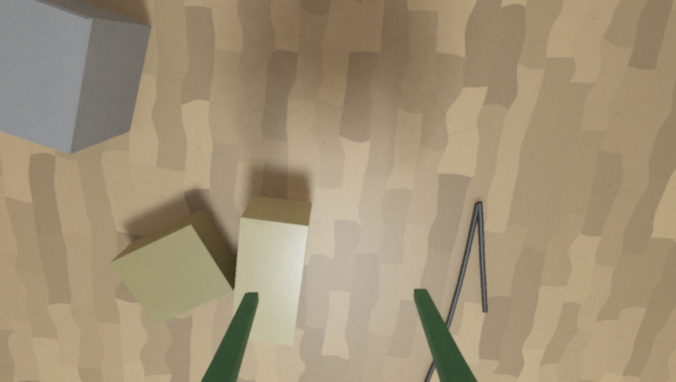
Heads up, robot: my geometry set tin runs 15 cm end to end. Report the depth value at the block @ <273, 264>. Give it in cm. About 21.6 cm
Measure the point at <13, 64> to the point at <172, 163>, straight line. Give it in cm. About 8.5 cm
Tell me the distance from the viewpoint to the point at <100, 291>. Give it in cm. About 26 cm
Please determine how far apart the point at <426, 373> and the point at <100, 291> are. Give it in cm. About 21.3 cm
